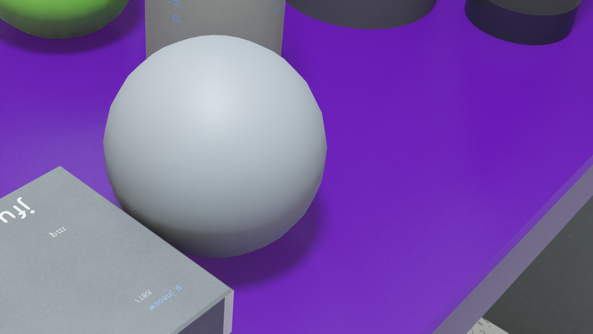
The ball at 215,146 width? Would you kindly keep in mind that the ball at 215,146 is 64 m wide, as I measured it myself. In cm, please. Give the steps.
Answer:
64 m can't be right, so I'll go by the picture.
Distance from the camera ≈ 27.1 cm
Opposite edges: (126, 79), (307, 209)
Size in pixels = √((307 - 126)² + (209 - 79)²) = 223 px
Focal length ≈ 940 px
Real size = distance from the camera × size in pixels / focal length = 27.1 × 223 / 940 = 6.4 cm
